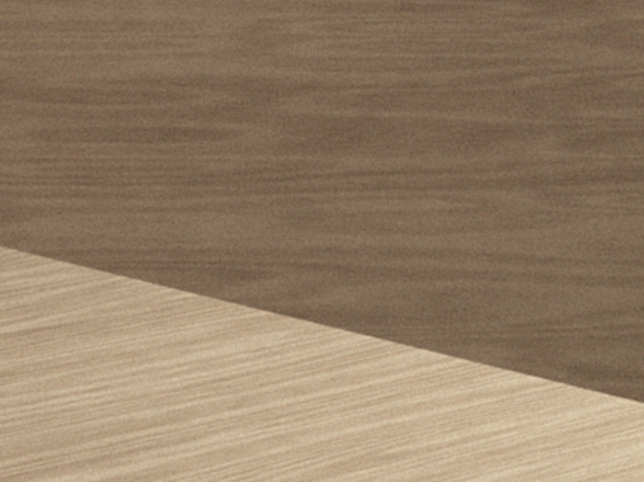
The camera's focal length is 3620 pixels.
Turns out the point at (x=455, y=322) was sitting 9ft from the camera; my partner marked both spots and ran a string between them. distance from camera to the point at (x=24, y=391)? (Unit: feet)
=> 3ft
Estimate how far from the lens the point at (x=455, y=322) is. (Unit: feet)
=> 9ft
